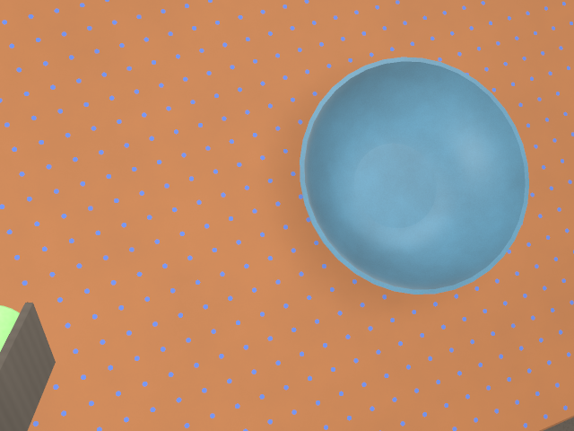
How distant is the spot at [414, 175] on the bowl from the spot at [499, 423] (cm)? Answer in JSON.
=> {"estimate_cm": 18.7}
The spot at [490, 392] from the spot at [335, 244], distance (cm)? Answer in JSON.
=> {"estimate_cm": 16}
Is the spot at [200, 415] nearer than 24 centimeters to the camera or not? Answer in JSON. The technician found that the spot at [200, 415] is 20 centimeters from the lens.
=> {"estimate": true}
